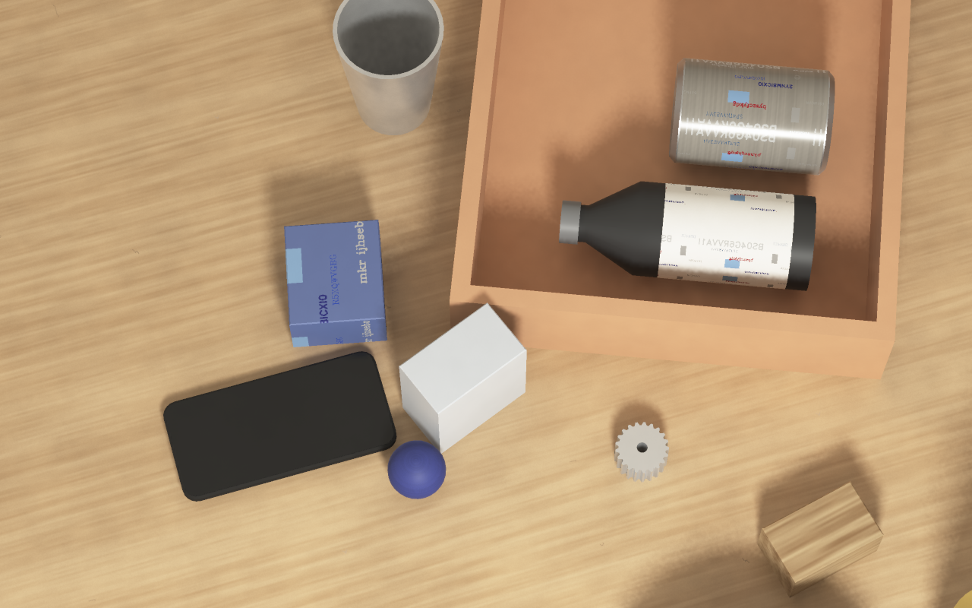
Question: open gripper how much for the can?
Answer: About 7 cm

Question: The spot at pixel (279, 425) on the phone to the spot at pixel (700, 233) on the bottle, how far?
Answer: About 32 cm

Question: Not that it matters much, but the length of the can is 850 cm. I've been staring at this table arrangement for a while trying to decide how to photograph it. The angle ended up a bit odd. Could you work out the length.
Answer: Roughly 11 cm. The 850 cm figure must have the wrong number or unit.

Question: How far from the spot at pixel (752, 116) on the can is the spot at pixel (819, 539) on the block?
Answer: About 30 cm

